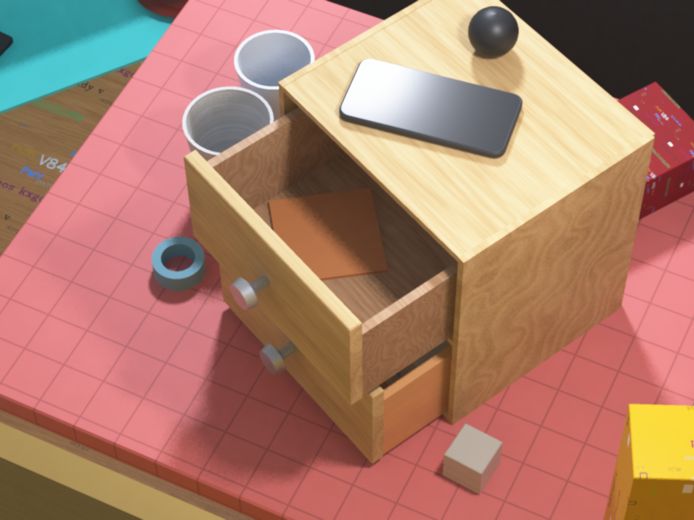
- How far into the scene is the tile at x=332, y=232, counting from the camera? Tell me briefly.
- Approximately 1.55 m.
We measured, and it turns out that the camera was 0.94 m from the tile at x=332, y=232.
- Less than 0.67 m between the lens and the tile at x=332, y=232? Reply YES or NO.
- NO
